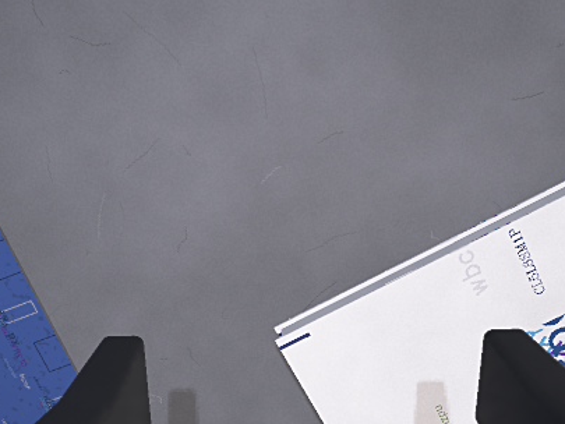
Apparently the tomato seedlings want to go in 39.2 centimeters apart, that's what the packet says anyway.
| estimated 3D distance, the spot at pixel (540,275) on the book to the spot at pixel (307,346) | 8 centimeters. |
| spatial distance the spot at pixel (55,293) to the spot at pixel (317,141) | 10.5 centimeters. |
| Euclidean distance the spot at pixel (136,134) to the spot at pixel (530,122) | 12.8 centimeters. |
